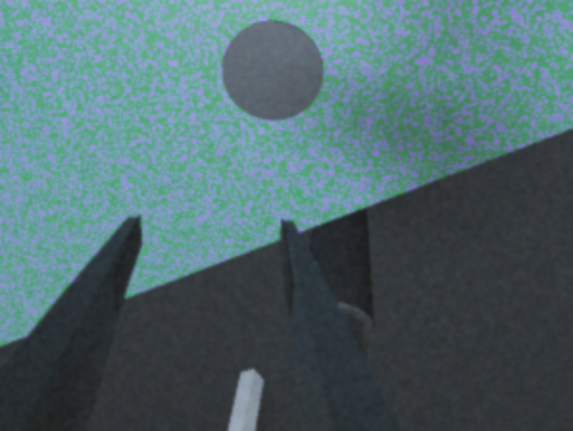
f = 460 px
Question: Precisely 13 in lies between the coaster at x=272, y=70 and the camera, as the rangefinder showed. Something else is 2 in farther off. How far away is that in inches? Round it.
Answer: 15 in

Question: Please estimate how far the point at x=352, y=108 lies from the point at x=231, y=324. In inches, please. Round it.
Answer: 46 in

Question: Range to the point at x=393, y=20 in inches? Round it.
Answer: 12 in

